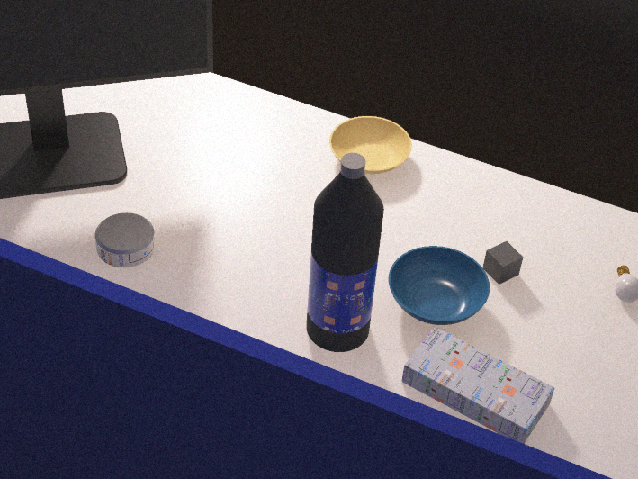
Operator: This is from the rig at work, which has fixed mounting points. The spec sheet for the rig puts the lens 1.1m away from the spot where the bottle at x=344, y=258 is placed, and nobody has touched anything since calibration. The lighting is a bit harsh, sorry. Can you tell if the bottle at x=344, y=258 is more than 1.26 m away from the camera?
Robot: Nope
